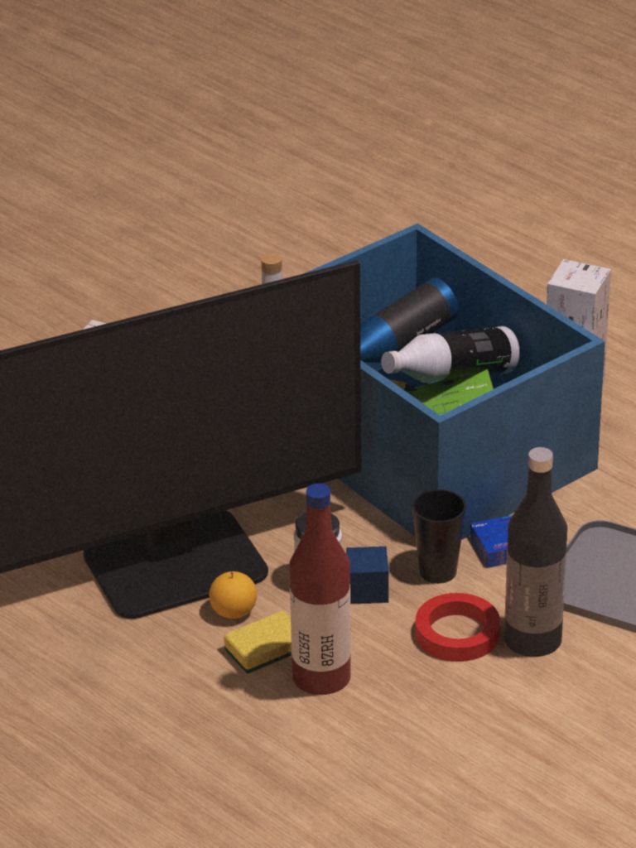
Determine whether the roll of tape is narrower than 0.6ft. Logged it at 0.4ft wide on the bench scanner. yep
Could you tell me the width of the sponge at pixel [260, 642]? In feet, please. 0.3
